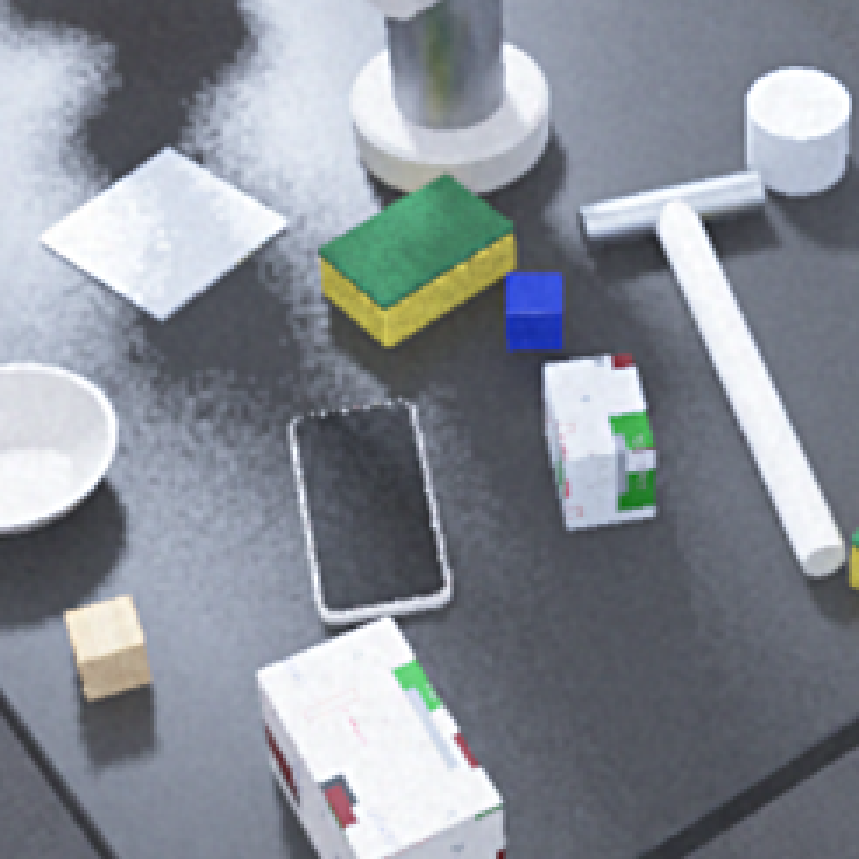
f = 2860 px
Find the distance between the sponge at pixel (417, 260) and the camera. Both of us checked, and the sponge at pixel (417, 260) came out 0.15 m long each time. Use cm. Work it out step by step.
Physical size = 15.0 cm (from the question)
Edges: (340, 306), (494, 209)
Apparent size = √((494 - 340)² + (306 - 209)²) = 182 px
Depth = focal length · physical size / apparent size = 2860 · 15.0 / 182 = 235.7 cm
